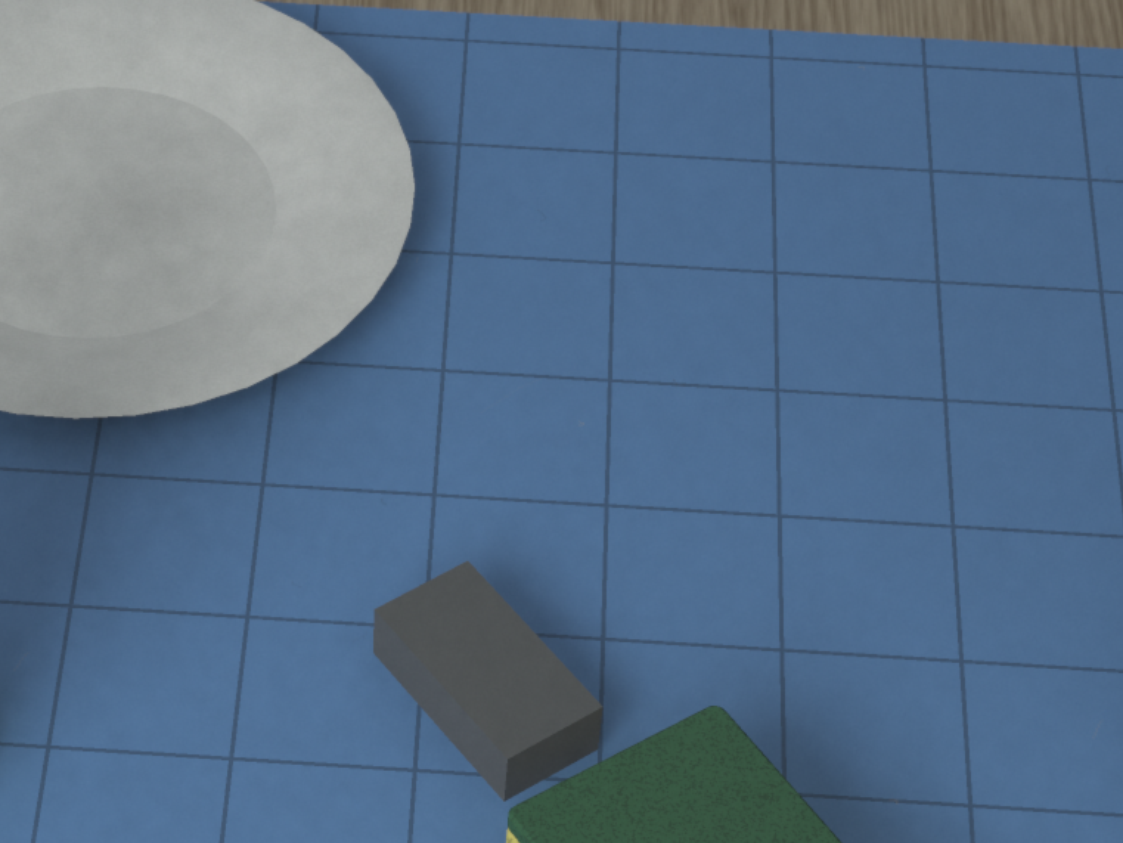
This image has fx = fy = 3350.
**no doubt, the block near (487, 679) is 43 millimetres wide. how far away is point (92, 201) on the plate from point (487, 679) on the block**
273 millimetres

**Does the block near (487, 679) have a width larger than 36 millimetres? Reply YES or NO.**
YES

